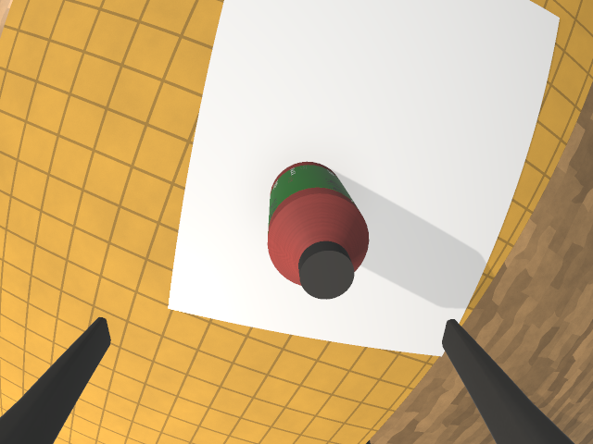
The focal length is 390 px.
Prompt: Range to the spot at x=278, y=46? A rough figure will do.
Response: roughly 31 cm

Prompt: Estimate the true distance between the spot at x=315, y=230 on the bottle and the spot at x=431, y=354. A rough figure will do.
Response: roughly 29 cm

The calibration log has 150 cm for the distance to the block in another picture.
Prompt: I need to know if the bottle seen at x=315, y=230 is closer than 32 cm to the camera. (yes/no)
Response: yes

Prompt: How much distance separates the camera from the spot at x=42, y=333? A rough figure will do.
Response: roughly 39 cm

